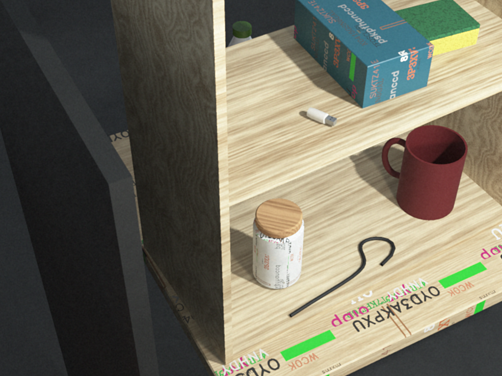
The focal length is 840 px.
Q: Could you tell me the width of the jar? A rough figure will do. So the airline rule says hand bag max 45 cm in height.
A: 7 cm or so.
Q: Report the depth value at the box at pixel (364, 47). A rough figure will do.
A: About 98 cm.
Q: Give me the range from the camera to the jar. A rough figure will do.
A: Approximately 109 cm.
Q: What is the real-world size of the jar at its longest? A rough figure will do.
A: I'd say 13 cm.
